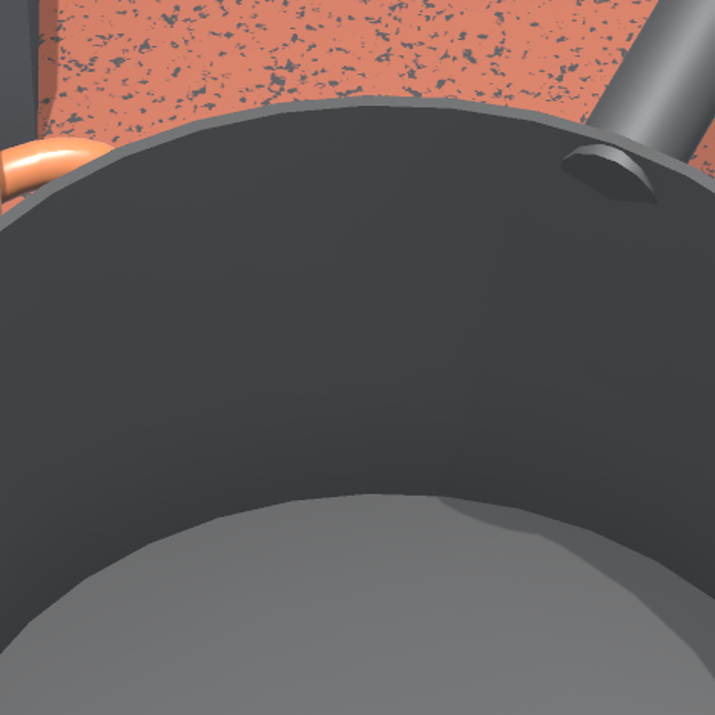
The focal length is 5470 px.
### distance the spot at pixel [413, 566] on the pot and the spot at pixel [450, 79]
156 mm

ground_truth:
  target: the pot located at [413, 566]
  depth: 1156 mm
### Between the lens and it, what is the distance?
1156 mm

